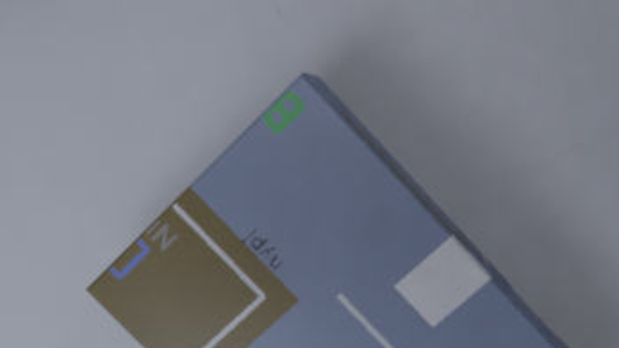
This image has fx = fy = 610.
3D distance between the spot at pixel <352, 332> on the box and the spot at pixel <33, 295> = 10.5 cm.
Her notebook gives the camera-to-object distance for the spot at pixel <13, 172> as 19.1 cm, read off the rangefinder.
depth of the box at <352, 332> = 15.2 cm.
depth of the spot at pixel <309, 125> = 14.8 cm.
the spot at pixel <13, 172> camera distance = 19.1 cm.
